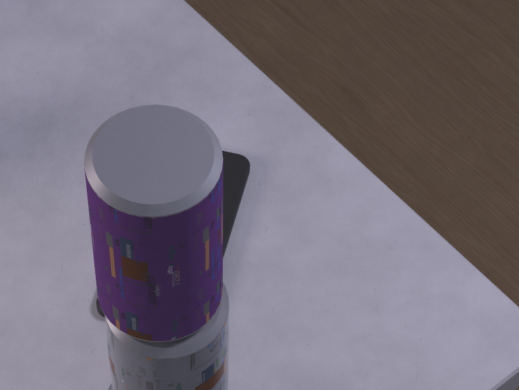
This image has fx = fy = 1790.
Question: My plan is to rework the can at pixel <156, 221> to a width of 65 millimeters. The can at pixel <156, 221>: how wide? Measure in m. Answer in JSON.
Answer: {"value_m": 0.064}

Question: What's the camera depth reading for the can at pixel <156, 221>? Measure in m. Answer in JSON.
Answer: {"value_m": 0.833}

